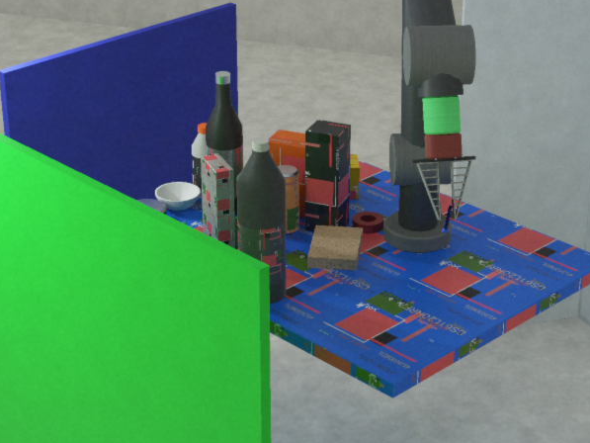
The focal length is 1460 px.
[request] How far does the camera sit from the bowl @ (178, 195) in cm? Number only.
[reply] 309
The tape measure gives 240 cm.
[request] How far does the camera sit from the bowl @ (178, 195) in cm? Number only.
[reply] 240
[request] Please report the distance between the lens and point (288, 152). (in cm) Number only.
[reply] 230
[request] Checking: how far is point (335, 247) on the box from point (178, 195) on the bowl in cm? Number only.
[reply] 33
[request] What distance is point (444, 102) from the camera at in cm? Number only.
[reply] 194
